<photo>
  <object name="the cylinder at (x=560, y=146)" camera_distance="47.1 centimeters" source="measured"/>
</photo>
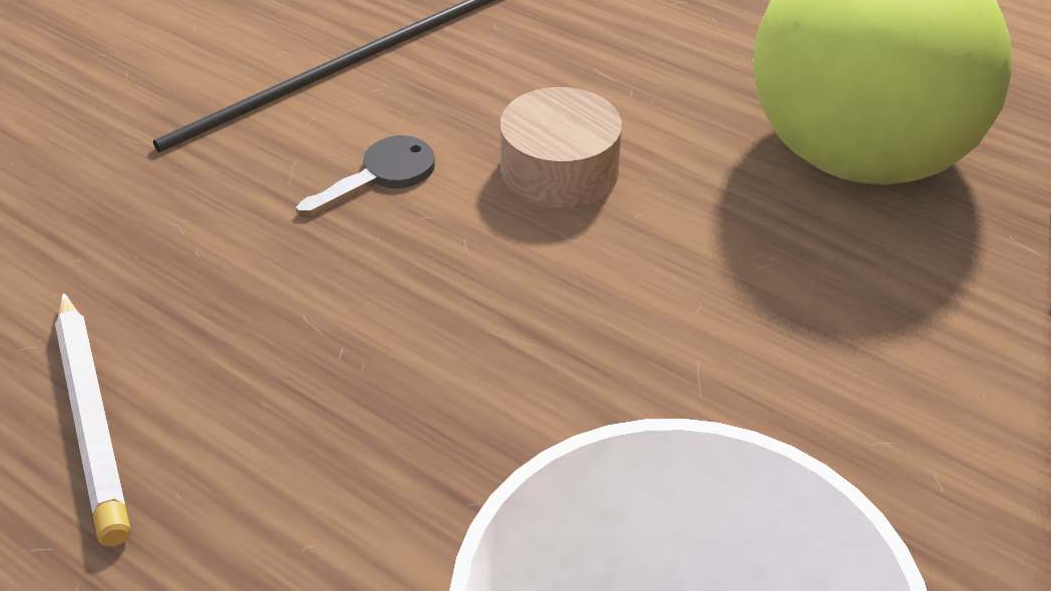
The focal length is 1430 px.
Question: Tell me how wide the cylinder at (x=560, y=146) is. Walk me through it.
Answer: Depth ≈ 47.1 cm (from the question)
Endpoints: (500, 147), (620, 147)
Size in the image = 620 - 500 = 120 px
True size = depth * size in the image / focal length = 47.1 * 120 / 1430 = 4.0 cm
